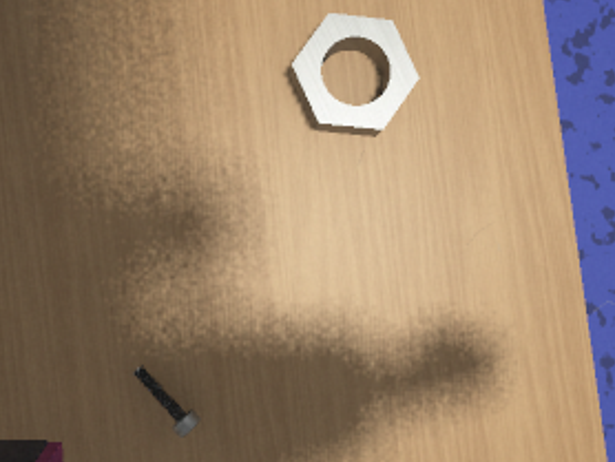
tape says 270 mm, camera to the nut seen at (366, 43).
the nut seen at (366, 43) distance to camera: 270 mm
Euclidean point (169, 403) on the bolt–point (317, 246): 75 mm
